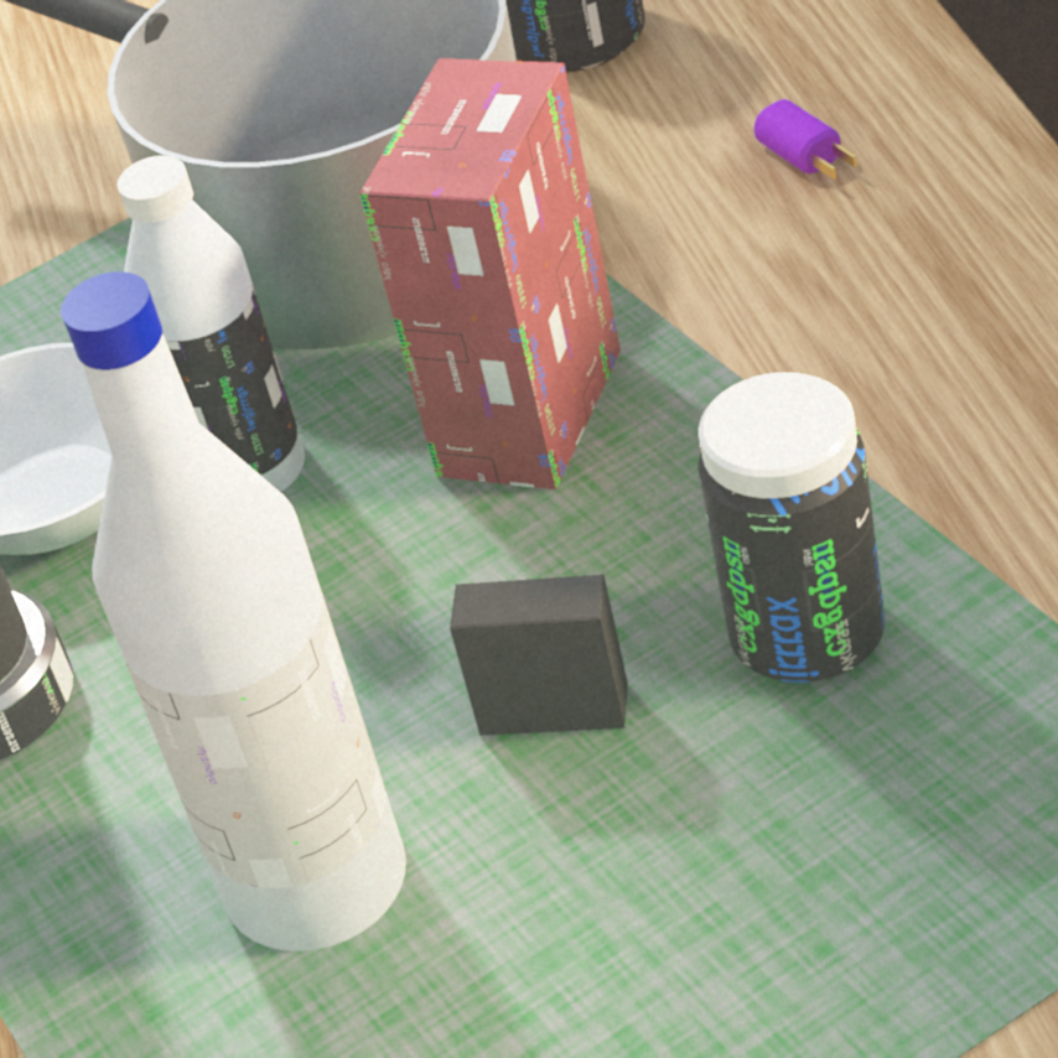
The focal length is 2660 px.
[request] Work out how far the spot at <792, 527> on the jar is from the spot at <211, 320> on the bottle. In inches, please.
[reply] 11.4
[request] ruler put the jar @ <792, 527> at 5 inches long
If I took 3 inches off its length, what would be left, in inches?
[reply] 2
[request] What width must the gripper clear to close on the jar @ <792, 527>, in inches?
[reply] 2.5
